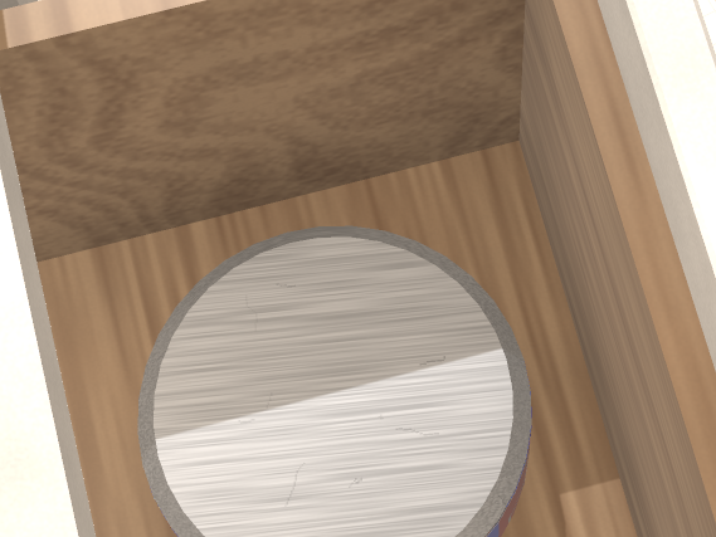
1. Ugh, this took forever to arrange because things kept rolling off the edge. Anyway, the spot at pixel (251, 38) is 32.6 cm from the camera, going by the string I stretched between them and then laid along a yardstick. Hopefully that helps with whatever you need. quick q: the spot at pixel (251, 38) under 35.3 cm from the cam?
Yep
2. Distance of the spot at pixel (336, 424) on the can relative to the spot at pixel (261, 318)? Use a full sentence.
The spot at pixel (336, 424) on the can and the spot at pixel (261, 318) are 2.4 cm apart.
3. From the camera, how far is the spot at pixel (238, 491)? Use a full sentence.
Relative to the camera, the spot at pixel (238, 491) sits at a depth of 34.9 cm.
